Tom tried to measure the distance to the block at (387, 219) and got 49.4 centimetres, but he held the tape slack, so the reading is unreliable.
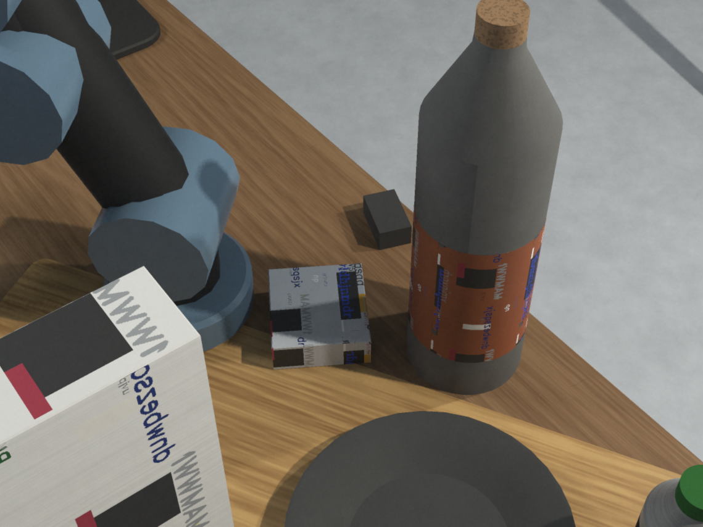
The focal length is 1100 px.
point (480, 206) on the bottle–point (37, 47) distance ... 28.2 centimetres
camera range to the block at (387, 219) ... 90.7 centimetres
